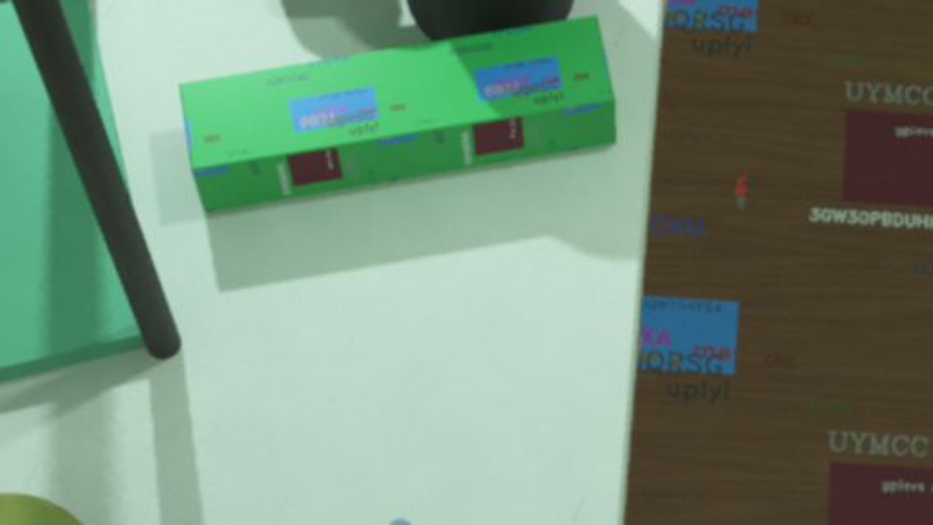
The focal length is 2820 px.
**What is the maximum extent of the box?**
0.18 metres

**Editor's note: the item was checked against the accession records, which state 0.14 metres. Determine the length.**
0.14 metres

